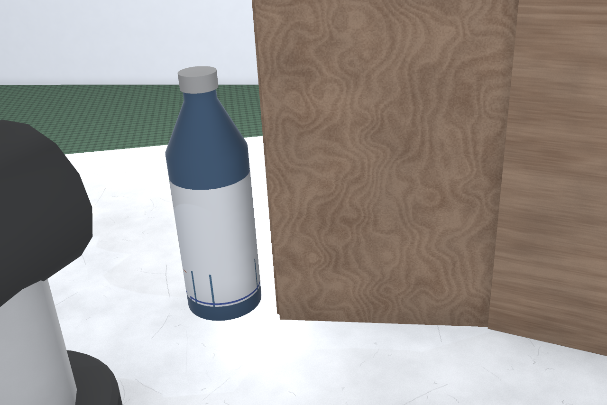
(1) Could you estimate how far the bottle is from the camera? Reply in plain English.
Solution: The depth is 53 centimeters.
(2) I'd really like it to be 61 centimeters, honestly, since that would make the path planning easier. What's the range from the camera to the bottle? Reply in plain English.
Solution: 53 centimeters.
